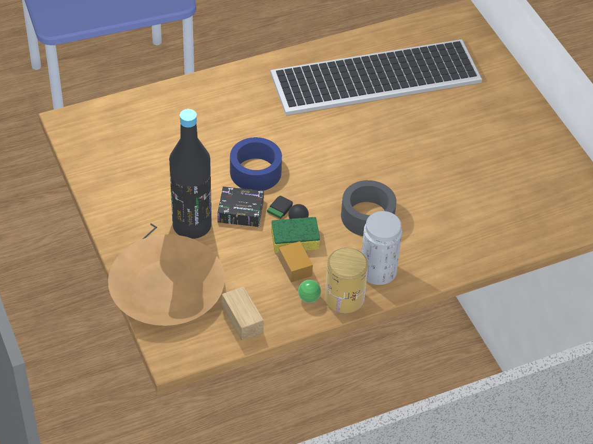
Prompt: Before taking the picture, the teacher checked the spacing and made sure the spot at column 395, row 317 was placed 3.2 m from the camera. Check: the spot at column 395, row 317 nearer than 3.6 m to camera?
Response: Yep.

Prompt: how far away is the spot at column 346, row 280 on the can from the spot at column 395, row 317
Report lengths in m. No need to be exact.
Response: 1 m.

